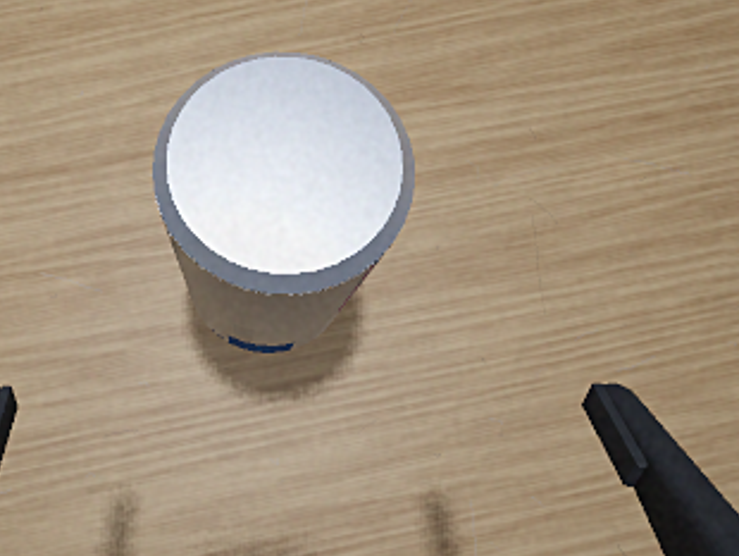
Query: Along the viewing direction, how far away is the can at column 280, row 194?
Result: 15.8 centimeters
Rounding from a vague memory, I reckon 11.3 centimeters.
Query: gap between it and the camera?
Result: 15.8 centimeters
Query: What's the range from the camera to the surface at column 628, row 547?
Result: 28 centimeters
